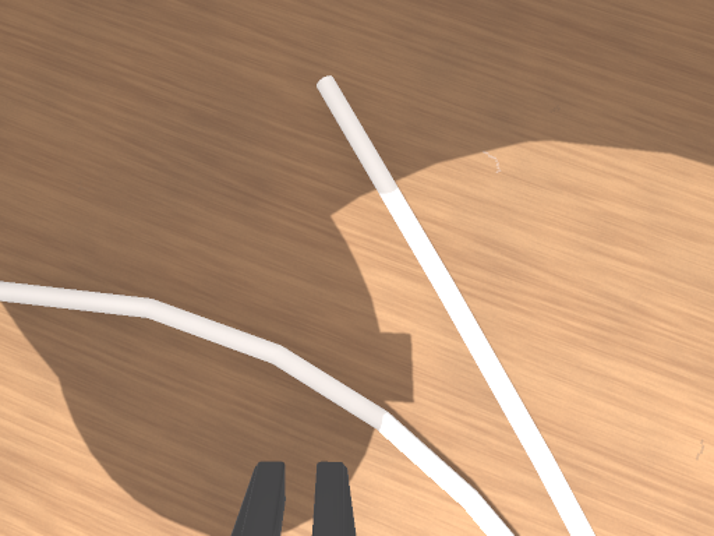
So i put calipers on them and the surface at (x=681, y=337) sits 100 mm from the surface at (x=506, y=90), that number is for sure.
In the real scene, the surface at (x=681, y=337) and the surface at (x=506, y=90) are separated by 100 mm, point to point.
